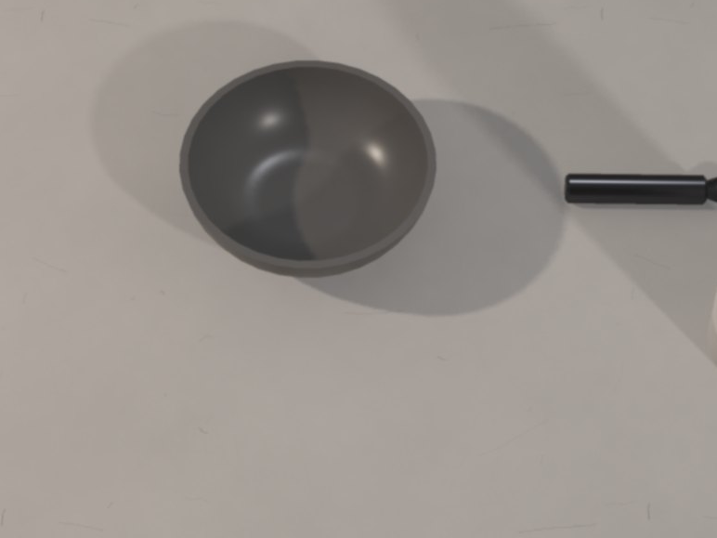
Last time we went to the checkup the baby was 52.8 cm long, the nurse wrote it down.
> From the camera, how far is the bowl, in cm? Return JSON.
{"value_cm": 87.8}
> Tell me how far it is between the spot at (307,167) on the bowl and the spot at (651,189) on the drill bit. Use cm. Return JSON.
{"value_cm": 12.3}
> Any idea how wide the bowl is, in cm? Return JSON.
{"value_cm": 8.9}
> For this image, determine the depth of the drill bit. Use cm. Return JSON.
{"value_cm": 86.7}
